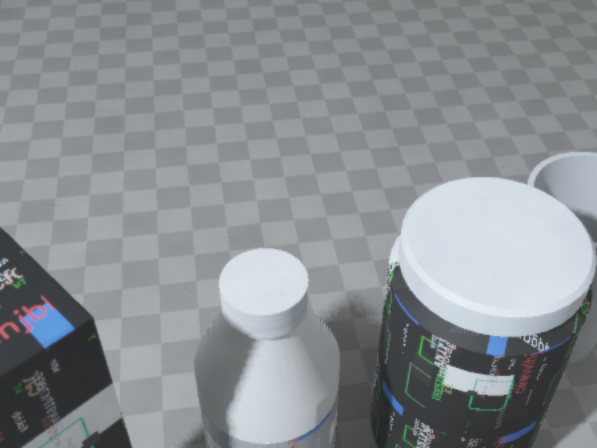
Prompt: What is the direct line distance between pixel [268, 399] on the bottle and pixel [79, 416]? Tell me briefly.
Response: Around 3 in, point to point.

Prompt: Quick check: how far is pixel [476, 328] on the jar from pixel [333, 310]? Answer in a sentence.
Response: I get 6.8 in.

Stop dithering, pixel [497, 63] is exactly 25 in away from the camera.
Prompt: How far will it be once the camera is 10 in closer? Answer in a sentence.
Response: That comes to 15 in.

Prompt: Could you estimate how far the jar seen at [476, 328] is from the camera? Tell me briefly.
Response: 10.8 in.

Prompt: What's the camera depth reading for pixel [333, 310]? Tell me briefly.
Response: 17.5 in.

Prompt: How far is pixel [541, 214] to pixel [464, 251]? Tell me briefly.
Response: 1.6 in

